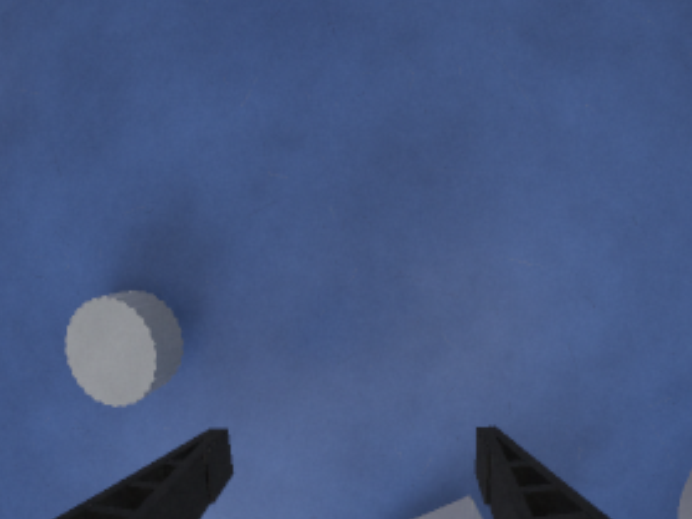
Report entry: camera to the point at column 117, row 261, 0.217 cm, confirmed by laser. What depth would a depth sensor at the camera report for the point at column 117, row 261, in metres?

It looks closer to 0.217m, so I'd double-check that 0.217 cm.

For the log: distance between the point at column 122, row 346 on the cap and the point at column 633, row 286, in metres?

0.201m

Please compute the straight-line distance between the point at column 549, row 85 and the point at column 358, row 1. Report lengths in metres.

0.084m

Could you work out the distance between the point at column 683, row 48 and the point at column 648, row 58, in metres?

0.019m

